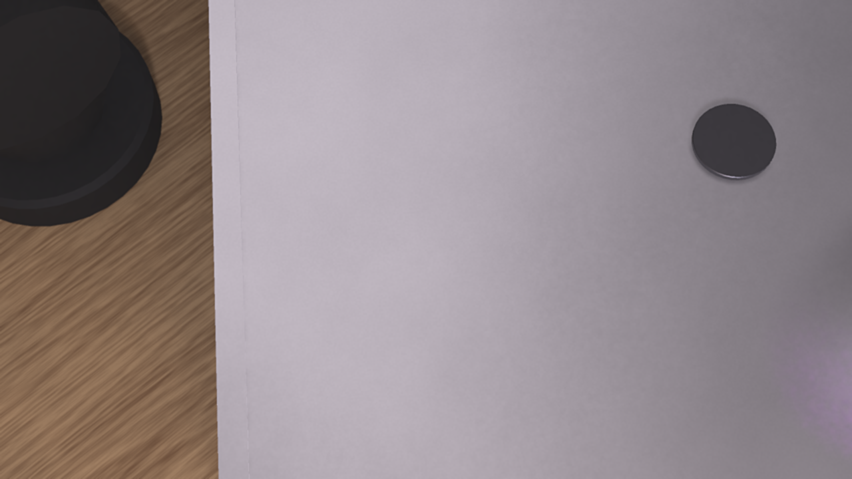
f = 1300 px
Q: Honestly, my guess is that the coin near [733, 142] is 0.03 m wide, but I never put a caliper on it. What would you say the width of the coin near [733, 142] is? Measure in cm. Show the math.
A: Distance from the camera ≈ 39.0 cm
Endpoints: (691, 142), (775, 142)
Span in pixels = 775 − 691 = 84 px
Actual span = distance from the camera × span in pixels ÷ focal length = 39.0 × 84 ÷ 1300 = 2.5 cm
